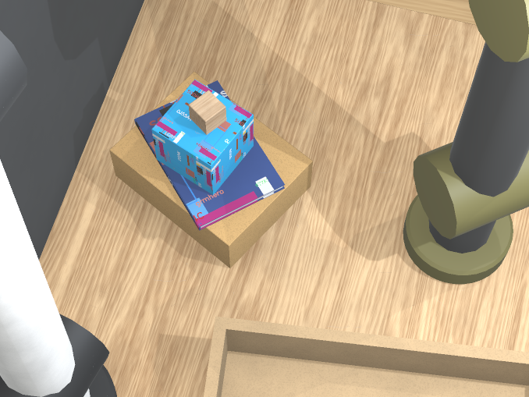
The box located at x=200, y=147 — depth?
1.25 metres
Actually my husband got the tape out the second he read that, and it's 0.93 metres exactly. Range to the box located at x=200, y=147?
0.93 metres
